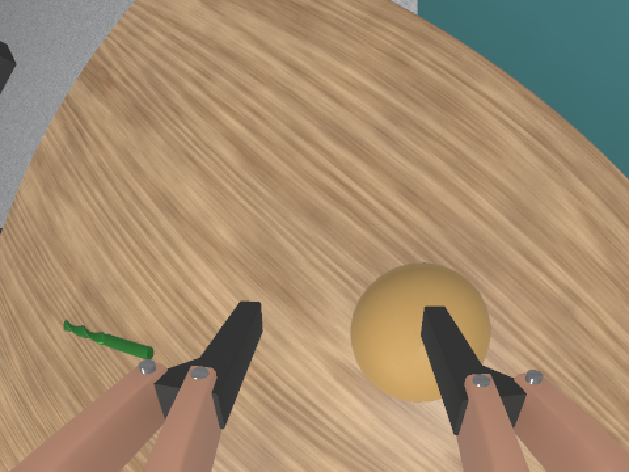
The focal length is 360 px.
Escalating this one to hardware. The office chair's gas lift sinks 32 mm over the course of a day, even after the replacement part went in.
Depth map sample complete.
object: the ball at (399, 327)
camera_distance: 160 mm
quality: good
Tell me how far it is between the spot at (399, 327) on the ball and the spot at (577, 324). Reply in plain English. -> 149 mm
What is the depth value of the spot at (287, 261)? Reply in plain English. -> 256 mm from the camera.
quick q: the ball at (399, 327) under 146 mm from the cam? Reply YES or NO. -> NO
